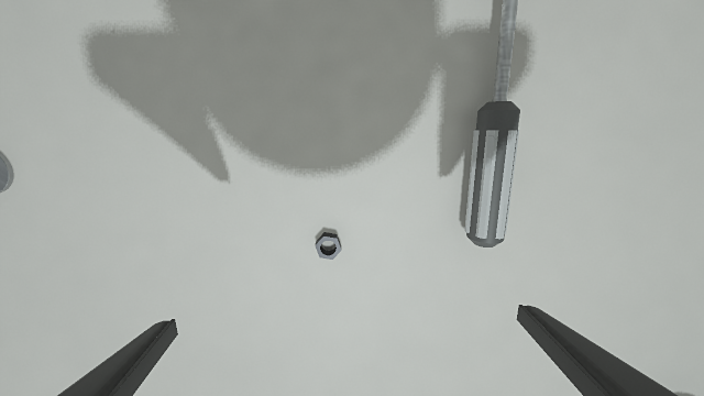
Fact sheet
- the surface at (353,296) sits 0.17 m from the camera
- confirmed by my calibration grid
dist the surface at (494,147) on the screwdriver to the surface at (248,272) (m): 0.138
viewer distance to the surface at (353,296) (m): 0.17
